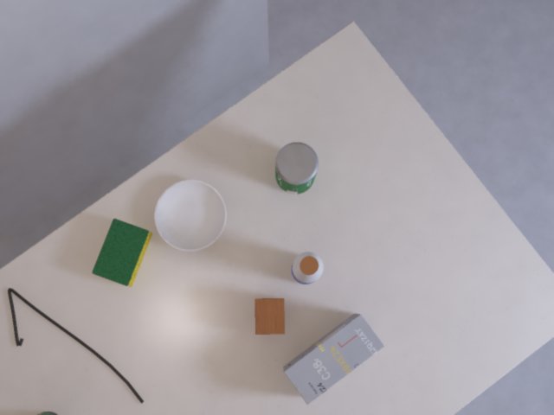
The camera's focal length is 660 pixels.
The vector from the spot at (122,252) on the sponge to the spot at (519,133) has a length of 150.2 centimetres.
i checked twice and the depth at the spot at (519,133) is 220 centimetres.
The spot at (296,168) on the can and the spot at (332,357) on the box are 32.7 centimetres apart.
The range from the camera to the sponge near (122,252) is 118.4 centimetres.
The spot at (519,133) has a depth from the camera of 220 centimetres.
